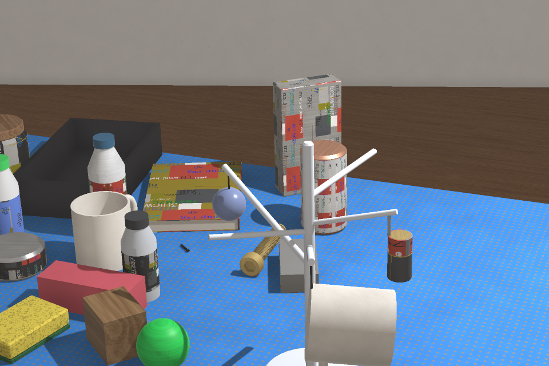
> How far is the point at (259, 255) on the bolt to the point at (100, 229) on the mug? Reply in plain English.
About 0.21 metres apart.
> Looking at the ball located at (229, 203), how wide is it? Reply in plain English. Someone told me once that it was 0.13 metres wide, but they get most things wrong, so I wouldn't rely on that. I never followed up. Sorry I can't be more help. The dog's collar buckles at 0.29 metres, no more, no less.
0.04 metres, roughly.
